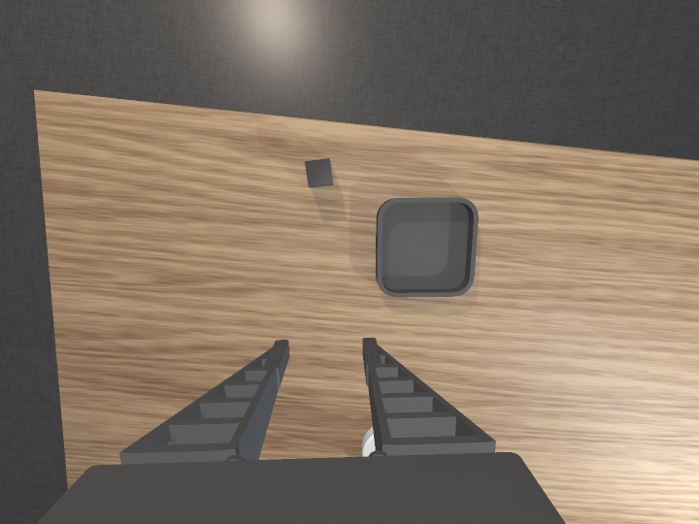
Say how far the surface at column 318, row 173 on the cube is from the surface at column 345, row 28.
33.8 in.
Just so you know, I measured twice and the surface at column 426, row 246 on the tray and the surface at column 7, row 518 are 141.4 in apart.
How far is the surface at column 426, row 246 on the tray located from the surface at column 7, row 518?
141.4 in.
